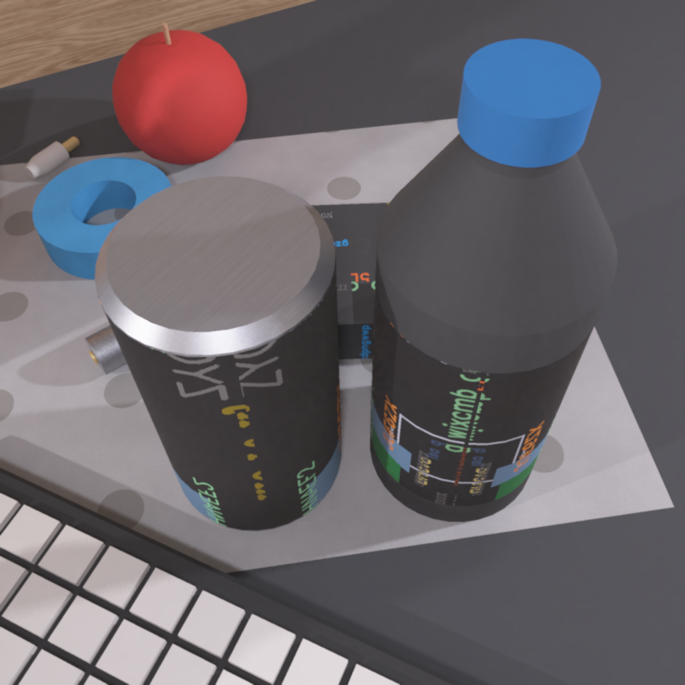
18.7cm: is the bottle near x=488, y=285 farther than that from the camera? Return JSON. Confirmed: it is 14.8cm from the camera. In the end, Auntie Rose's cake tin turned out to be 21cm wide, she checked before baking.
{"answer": false}
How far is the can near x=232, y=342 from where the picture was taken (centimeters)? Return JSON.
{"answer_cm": 15}
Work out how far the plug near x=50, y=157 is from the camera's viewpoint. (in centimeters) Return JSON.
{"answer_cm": 32.5}
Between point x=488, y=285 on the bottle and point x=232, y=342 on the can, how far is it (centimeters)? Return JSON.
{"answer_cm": 5.3}
